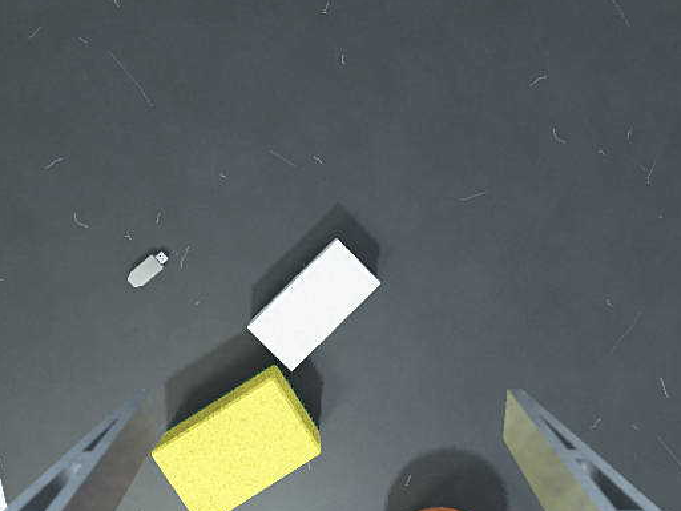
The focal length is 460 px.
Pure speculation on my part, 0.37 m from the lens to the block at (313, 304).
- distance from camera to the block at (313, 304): 0.354 m
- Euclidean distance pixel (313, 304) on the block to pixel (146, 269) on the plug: 0.134 m
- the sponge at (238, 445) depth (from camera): 0.341 m
